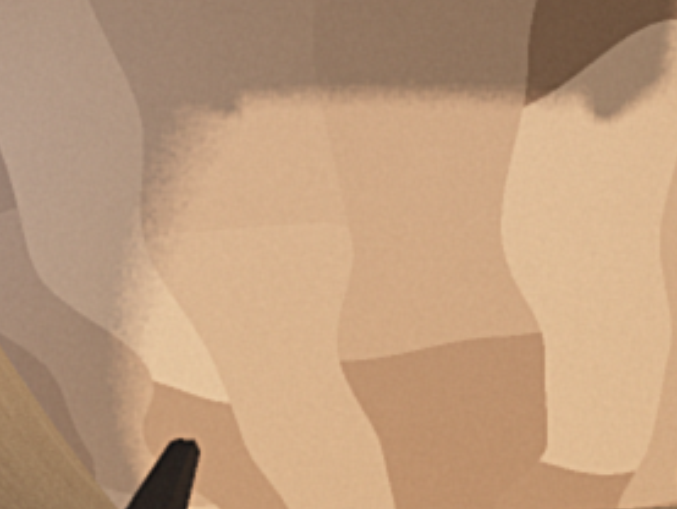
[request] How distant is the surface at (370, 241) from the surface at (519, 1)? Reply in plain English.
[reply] From the surface at (519, 1) to the surface at (370, 241) it is 90 mm.
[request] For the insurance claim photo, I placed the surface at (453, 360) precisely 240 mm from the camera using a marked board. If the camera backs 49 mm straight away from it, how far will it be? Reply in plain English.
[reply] That comes to 289 mm.
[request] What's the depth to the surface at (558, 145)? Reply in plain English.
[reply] The depth at the surface at (558, 145) is 183 mm.
